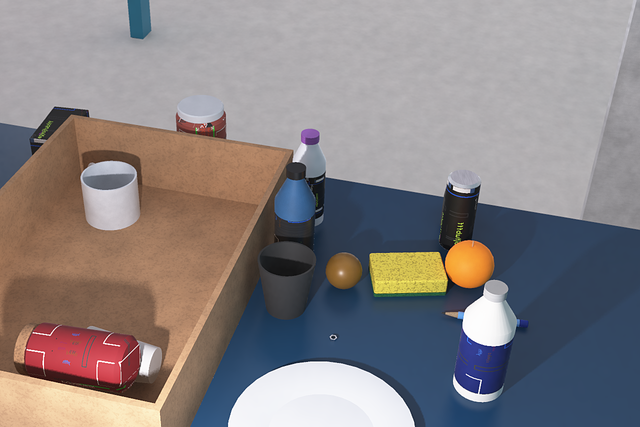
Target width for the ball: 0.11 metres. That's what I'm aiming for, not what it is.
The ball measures 0.05 metres across.
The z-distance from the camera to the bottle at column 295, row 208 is 1.38 metres.
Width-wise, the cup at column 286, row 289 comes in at 0.07 metres.
